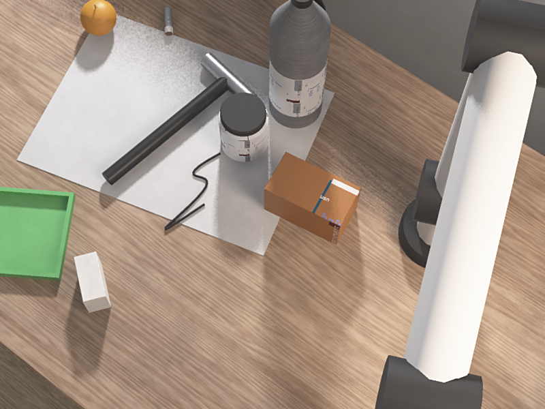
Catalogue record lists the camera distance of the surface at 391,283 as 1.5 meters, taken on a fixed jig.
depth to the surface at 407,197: 1.6 meters.
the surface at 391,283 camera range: 1.5 meters.
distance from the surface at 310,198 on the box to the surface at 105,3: 0.5 meters.
